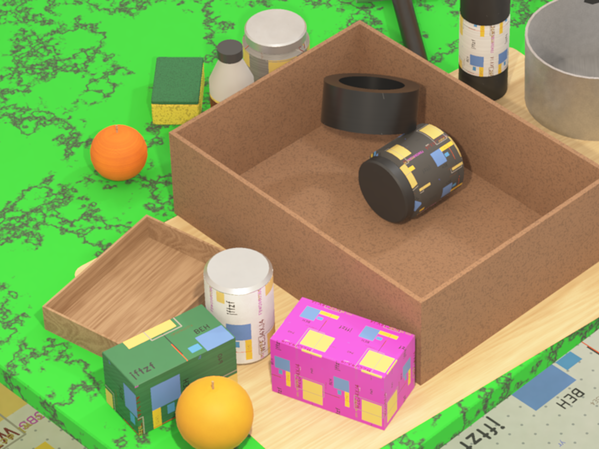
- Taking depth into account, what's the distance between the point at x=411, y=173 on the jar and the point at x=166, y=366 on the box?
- approx. 0.4 meters
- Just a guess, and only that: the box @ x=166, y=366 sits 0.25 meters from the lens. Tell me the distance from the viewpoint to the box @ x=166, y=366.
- approx. 2.8 meters
